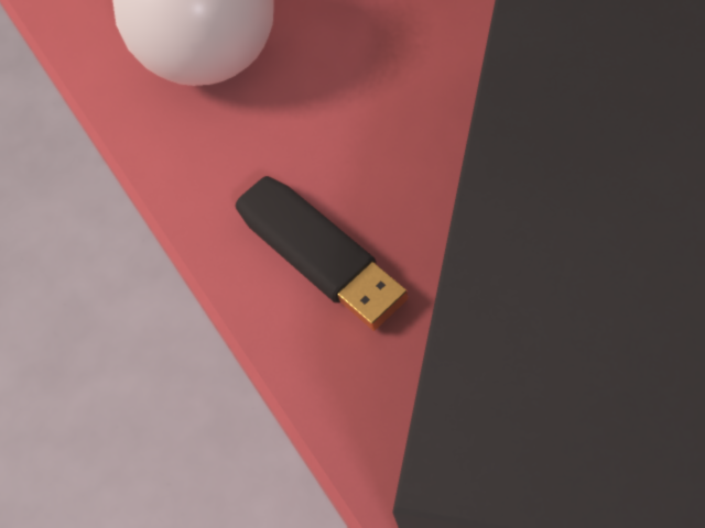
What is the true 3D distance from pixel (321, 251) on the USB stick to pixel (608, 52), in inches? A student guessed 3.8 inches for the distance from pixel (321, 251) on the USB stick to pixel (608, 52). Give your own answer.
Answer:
About 3.3 inches.
